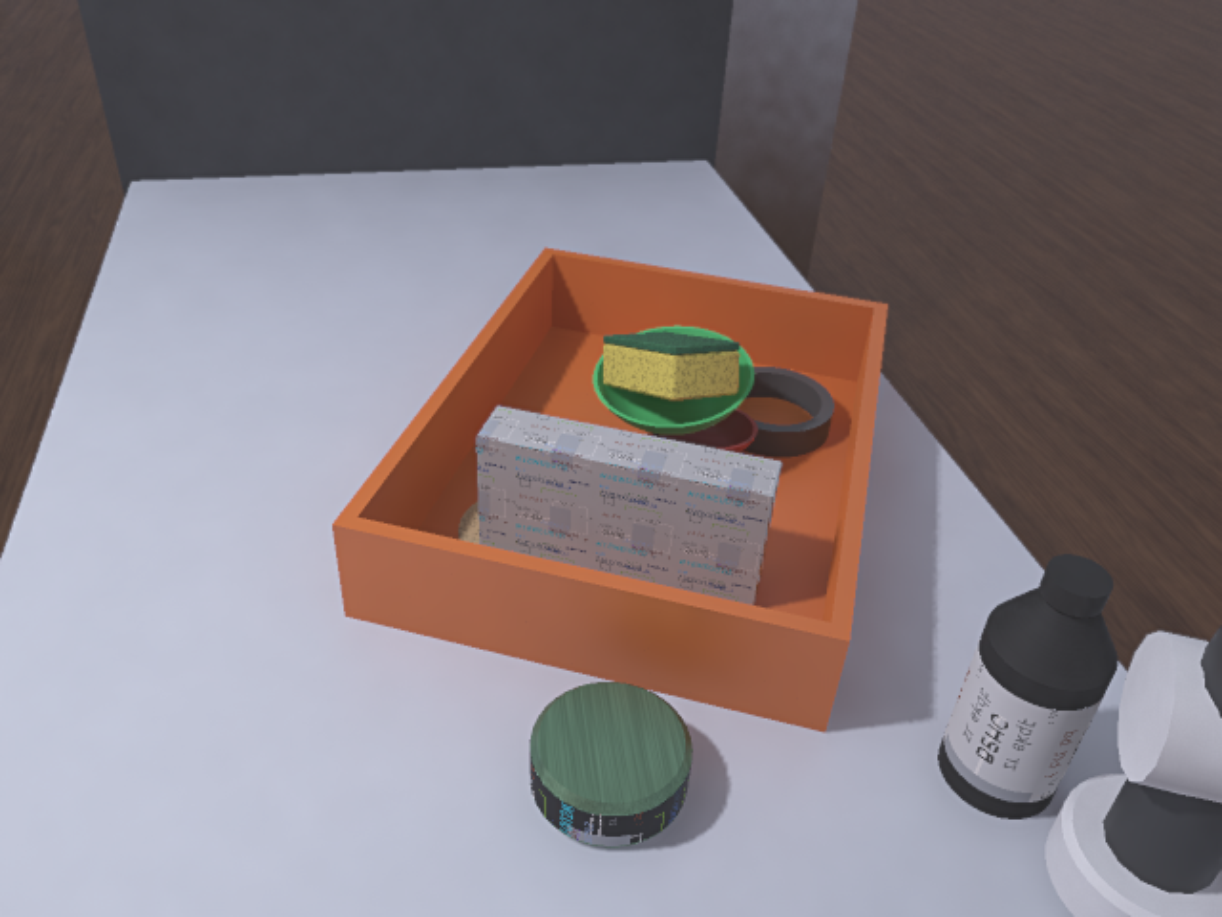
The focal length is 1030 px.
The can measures 82 mm across.
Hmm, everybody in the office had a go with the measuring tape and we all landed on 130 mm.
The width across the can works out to 130 mm.
